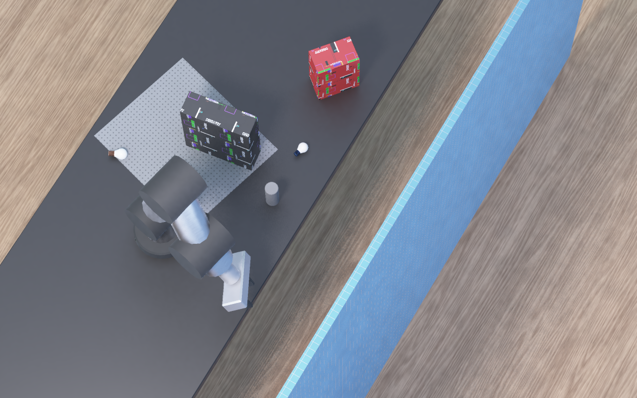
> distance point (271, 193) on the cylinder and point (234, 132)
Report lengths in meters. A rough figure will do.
0.2 m.
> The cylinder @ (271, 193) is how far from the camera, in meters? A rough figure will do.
5.1 m.
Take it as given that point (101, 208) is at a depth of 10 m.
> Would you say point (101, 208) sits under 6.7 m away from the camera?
No.
